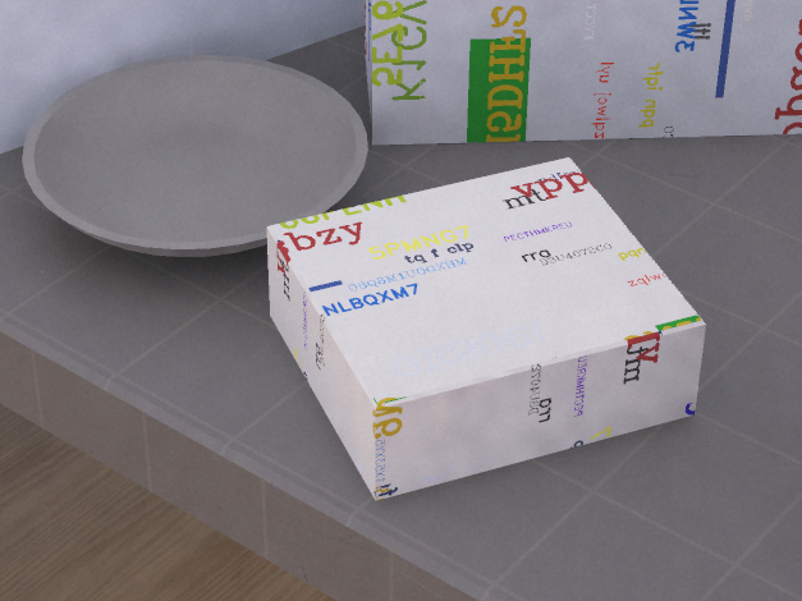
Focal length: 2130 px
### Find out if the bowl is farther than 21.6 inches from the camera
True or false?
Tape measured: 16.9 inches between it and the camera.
False.

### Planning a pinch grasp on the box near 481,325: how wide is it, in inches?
2.6 inches.

